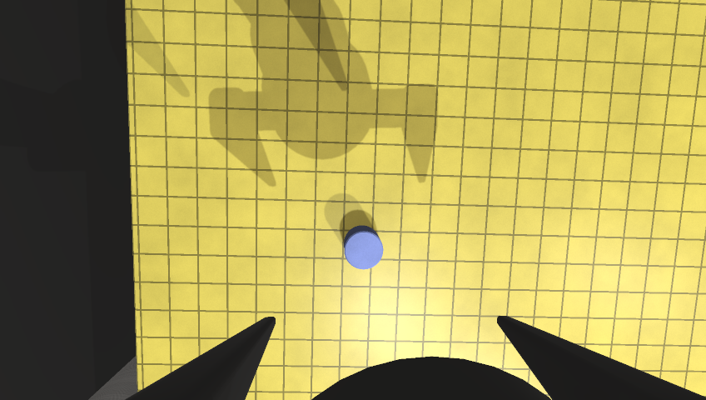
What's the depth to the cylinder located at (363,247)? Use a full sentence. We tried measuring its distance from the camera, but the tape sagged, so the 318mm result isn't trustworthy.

The cylinder located at (363,247) has a depth from the camera of 259mm.

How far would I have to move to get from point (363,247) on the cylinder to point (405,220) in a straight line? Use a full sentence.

In the real scene, point (363,247) on the cylinder and point (405,220) are separated by 48mm, point to point.

